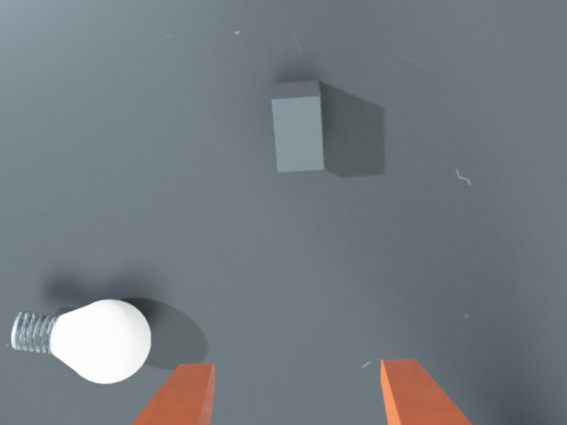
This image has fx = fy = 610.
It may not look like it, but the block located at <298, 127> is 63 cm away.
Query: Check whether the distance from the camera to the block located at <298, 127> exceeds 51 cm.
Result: Yes
